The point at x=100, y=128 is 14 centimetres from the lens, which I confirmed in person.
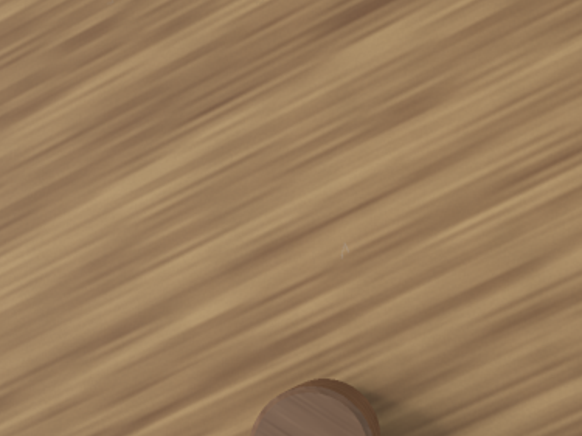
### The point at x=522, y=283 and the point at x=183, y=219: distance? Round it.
7 centimetres.

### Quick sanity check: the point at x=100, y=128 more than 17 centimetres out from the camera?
No.

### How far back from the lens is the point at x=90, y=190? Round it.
14 centimetres.

